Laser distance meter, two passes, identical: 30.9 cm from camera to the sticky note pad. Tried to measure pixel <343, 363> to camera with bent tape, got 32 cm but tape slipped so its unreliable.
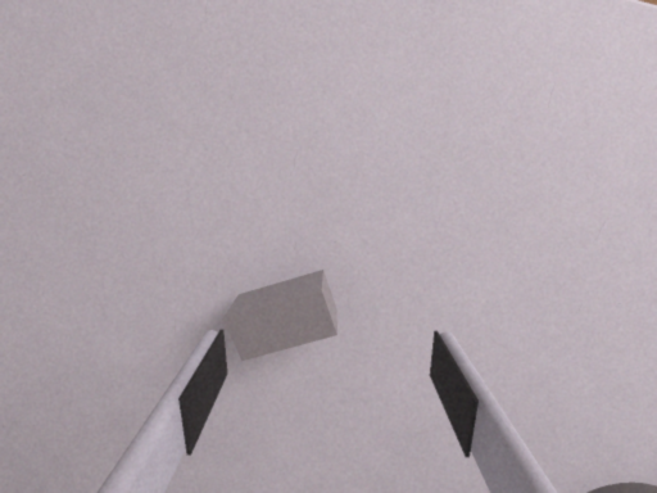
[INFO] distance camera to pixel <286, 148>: 15.8 cm
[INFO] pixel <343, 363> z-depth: 19.1 cm
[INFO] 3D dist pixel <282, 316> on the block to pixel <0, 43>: 17.4 cm
